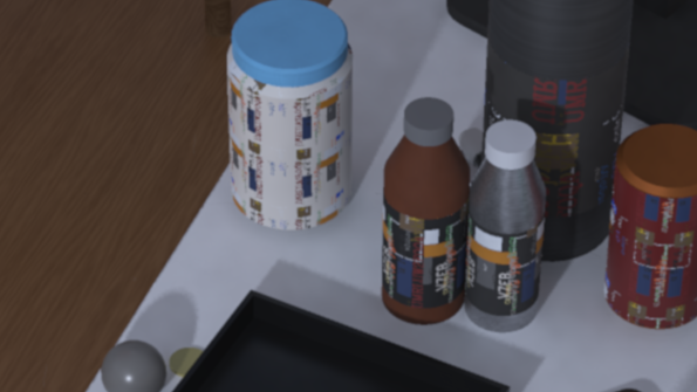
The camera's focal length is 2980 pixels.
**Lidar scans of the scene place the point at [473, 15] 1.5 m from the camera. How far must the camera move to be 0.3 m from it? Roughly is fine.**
1.2 m.

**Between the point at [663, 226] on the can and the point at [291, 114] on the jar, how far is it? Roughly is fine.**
Approx. 0.2 m.

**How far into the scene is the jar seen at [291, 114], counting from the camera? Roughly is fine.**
Approx. 1.3 m.

